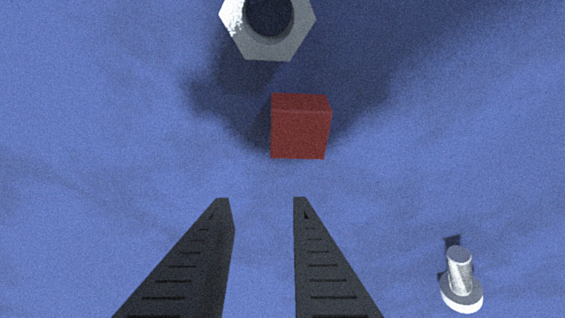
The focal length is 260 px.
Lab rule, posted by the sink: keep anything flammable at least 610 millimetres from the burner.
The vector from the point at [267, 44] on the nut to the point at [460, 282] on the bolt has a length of 227 millimetres.
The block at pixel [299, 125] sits 122 millimetres from the camera.
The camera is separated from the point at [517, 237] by 210 millimetres.
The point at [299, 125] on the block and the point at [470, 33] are 90 millimetres apart.
